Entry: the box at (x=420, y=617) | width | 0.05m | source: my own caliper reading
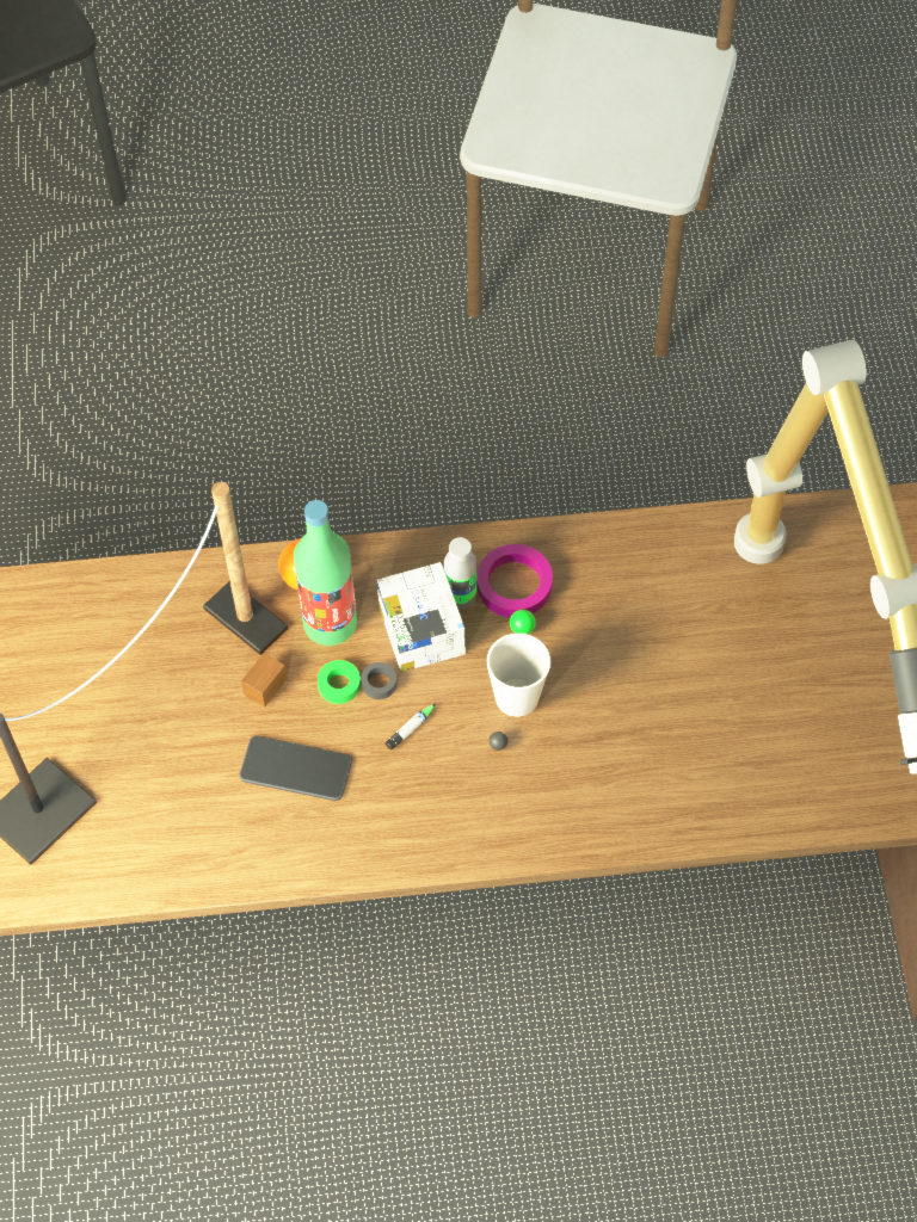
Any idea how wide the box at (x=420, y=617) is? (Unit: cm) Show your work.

True span = 5.0 cm (your figure)
So the width is 5.0 cm.
